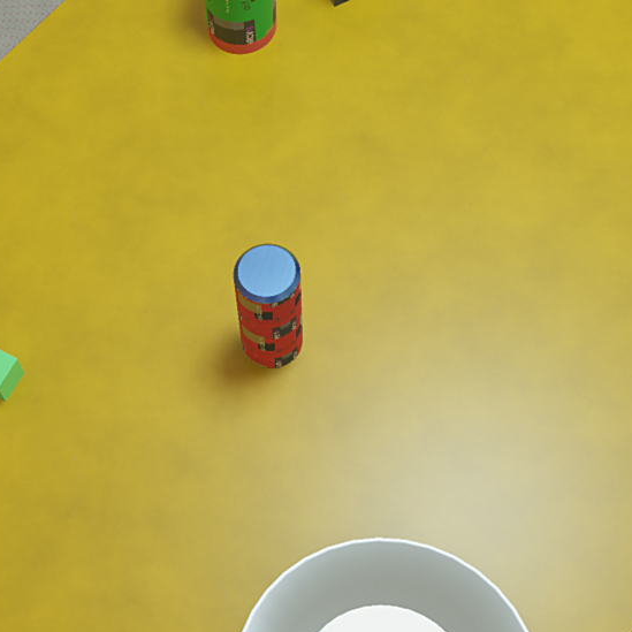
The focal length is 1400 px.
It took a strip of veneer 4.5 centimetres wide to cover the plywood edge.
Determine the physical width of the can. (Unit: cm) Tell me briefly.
5.1 centimetres
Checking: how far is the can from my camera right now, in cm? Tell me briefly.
Roughly 109.9 centimetres.
